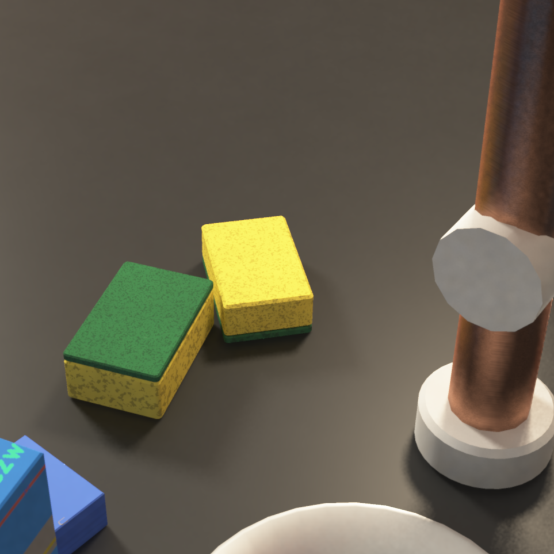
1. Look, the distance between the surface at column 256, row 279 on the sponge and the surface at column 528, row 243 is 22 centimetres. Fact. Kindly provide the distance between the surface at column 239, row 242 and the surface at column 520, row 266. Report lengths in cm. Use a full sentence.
From the surface at column 239, row 242 to the surface at column 520, row 266 it is 24.7 centimetres.
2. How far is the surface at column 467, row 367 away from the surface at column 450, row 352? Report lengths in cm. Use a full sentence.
Between the surface at column 467, row 367 and the surface at column 450, row 352, the distance is 10.8 centimetres.
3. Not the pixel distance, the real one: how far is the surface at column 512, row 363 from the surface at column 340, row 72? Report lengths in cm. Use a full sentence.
Measured in 3D, the distance from the surface at column 512, row 363 to the surface at column 340, row 72 is 43 centimetres.
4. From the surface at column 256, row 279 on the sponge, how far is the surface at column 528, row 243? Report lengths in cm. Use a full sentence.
The Euclidean distance from the surface at column 256, row 279 on the sponge to the surface at column 528, row 243 measures 22 centimetres.
